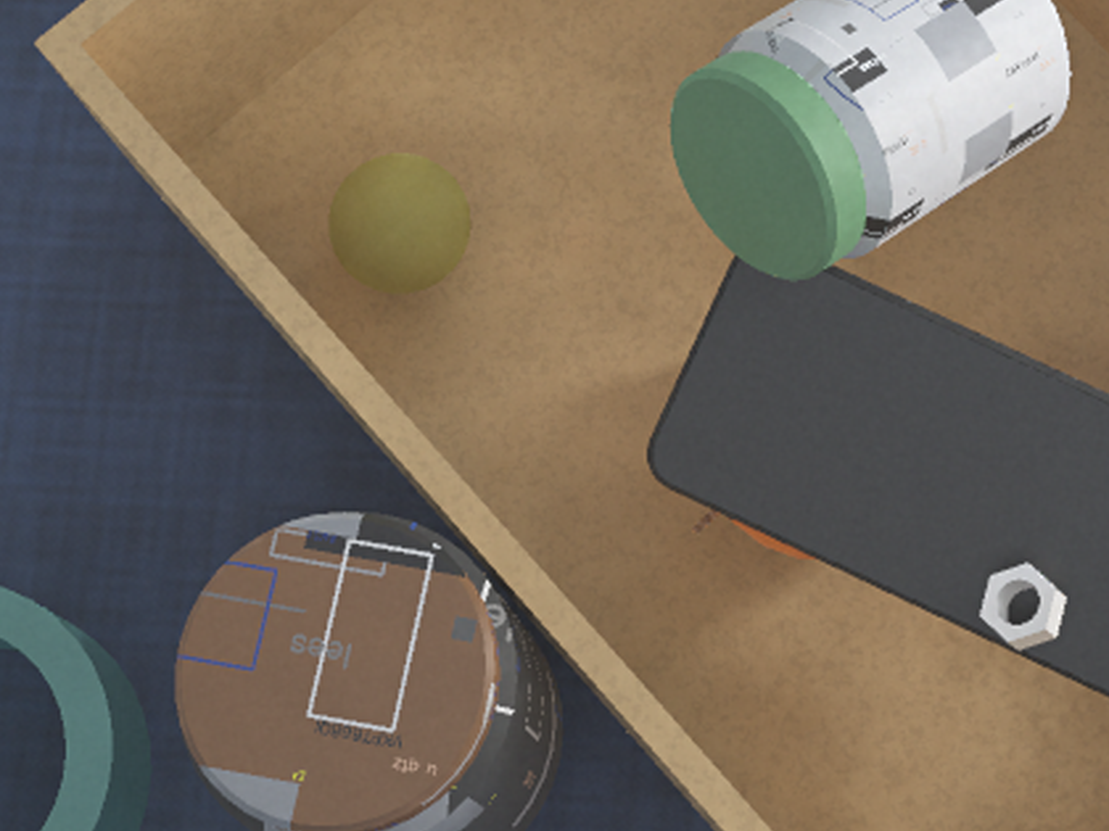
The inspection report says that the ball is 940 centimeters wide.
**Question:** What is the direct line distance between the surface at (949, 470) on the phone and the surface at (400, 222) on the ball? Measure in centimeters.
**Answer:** Around 18.8 centimeters.

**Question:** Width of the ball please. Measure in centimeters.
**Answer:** About 4.2 centimeters, going by the photo. Is 940 centimeters a typo?

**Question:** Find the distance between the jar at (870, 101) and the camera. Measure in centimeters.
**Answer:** Around 82.4 centimeters.

